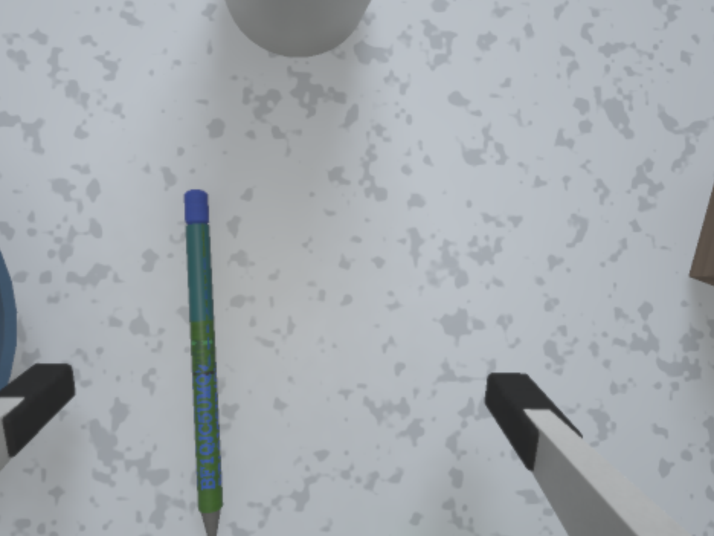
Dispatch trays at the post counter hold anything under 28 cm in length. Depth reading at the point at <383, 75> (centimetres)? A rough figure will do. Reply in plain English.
The camera is separated from the point at <383, 75> by 14 cm.

